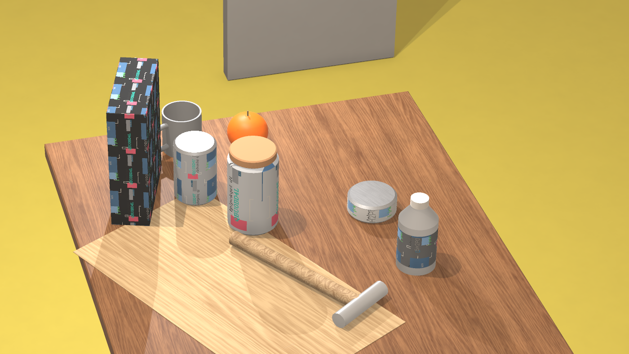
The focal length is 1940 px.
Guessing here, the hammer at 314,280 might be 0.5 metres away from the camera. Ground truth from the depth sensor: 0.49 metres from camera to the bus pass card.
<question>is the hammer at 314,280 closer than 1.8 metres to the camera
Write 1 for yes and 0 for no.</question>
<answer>0</answer>
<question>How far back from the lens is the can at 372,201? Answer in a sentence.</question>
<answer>Along the camera's viewing axis, the can at 372,201 is 3.28 metres out.</answer>
